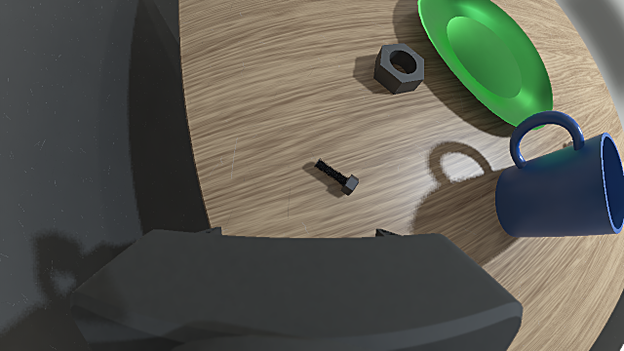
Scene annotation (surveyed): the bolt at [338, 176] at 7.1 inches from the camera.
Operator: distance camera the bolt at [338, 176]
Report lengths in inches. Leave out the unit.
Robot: 7.1
